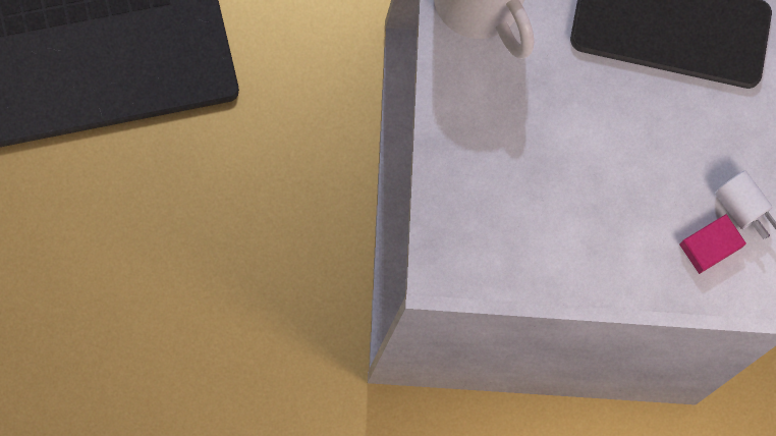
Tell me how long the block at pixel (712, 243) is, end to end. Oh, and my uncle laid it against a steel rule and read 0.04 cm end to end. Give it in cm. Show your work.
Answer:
0.04 cm can't be right, so I'll go by the picture.
Distance from the camera ~ 165.7 cm
Edge pixels: (689, 258), (736, 229)
Span in pixels = sqrt((736 - 689)**2 + (258 - 229)**2) = 55 px
Focal length ~ 2190 px
Actual span = distance from the camera * span in pixels / focal length = 165.7 * 55 / 2190 = 4.2 cm
